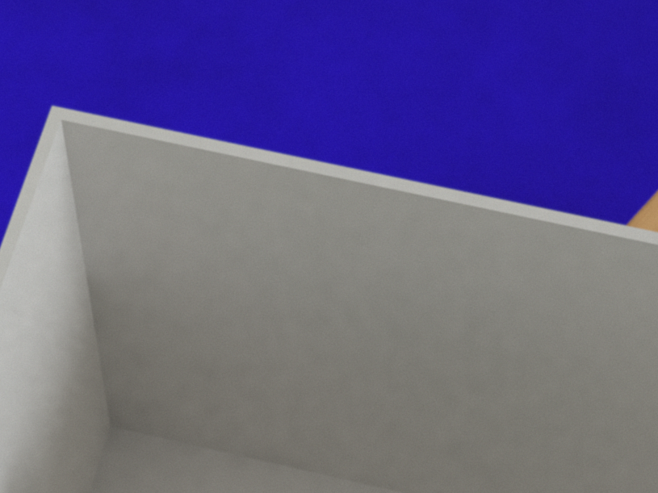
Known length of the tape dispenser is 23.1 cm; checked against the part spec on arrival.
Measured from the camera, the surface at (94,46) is 95.7 cm away.
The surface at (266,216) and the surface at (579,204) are 25.6 cm apart.
